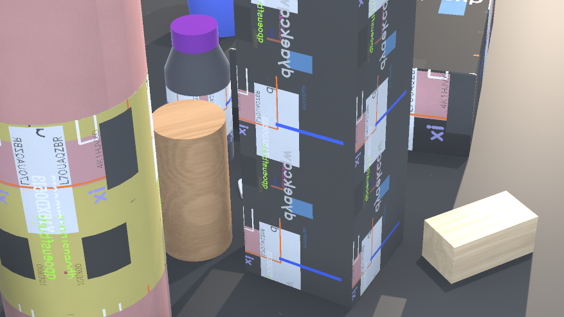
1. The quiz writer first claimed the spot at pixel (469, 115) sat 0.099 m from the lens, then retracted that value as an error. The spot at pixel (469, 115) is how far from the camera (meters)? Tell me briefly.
The depth at the spot at pixel (469, 115) is 0.679 m.
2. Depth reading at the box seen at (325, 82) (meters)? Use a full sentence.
Along the camera's viewing axis, the box seen at (325, 82) is 0.504 m out.
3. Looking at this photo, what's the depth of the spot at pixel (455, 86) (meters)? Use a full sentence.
The spot at pixel (455, 86) is at a depth of 0.67 m.
